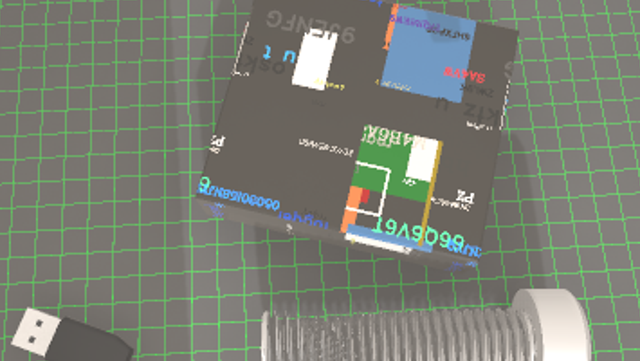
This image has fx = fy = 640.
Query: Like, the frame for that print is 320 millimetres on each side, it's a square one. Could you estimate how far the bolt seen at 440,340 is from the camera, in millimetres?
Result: Along the camera's viewing axis, the bolt seen at 440,340 is 180 millimetres out.
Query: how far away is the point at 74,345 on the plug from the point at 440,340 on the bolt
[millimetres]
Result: The straight-line distance between the point at 440,340 on the bolt and the point at 74,345 on the plug is 111 millimetres.
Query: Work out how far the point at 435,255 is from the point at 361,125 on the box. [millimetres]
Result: A string stretched from the point at 361,125 on the box to the point at 435,255 would measure 46 millimetres.
